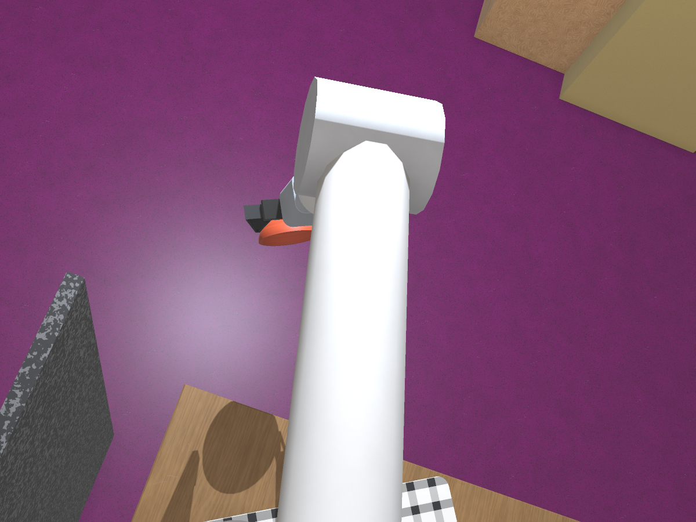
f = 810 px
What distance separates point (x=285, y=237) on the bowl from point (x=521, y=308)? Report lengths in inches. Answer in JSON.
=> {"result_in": 51.5}
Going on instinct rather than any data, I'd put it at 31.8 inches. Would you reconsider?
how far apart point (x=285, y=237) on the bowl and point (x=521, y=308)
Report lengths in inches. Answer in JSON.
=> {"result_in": 51.5}
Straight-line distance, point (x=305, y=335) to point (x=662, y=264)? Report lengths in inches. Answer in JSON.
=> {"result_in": 80.5}
